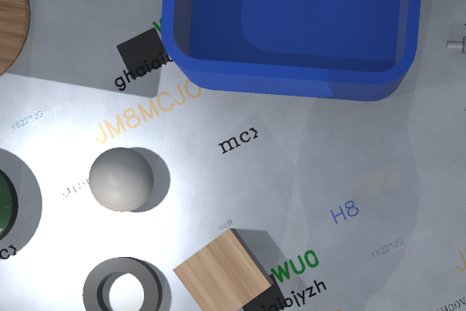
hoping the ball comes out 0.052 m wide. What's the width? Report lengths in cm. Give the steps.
Distance ≈ 69.1 cm
Edge pixels: (98, 156), (144, 202)
Span in the image = √((144 - 98)² + (202 - 156)²) = 65 px
Focal length ≈ 1060 px
Physical span = distance · span in the image / focal length = 69.1 · 65 / 1060 = 4.2 cm
